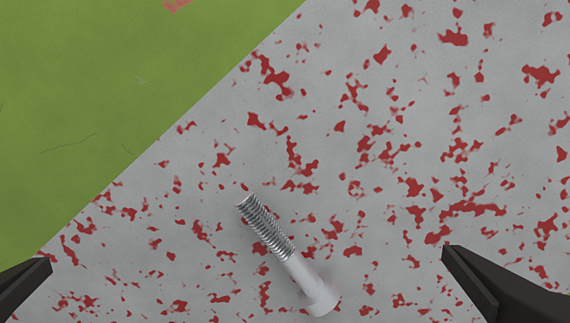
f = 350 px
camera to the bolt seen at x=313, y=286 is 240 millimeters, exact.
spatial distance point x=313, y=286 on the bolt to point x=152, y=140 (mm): 146
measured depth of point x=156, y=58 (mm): 215
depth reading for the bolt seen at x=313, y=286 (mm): 240
